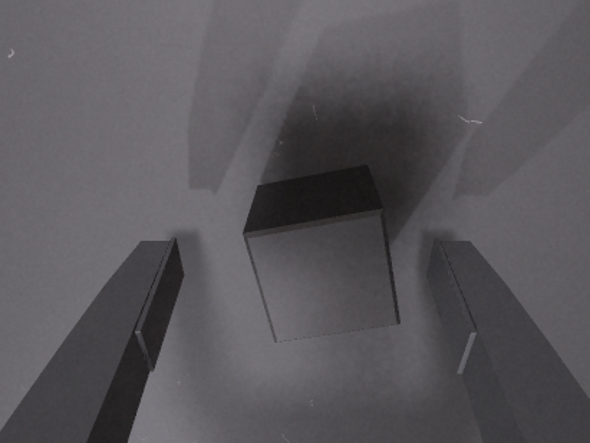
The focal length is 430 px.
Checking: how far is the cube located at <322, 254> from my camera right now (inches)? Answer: 3.8 inches
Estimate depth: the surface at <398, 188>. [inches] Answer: 4.8 inches
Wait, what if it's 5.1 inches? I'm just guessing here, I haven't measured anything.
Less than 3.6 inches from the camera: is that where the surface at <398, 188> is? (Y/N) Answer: N
